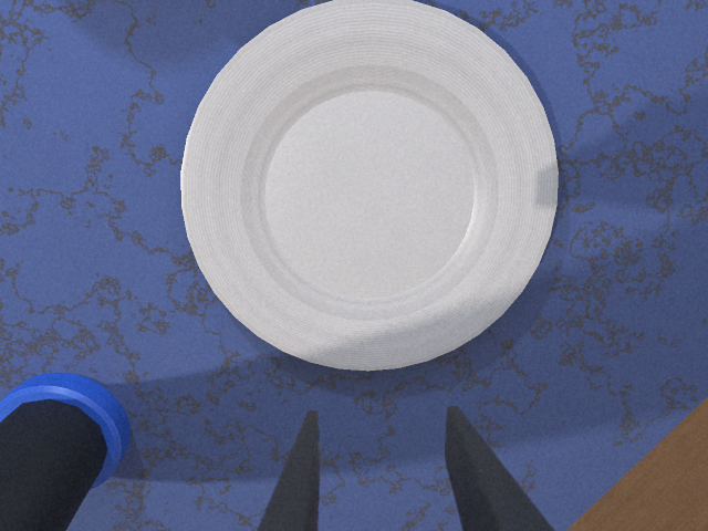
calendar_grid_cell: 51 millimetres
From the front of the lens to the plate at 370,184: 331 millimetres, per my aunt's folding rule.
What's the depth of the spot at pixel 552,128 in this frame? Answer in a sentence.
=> The distance between the lens and the spot at pixel 552,128 is 327 millimetres.
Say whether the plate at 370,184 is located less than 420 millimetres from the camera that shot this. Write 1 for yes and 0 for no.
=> 1
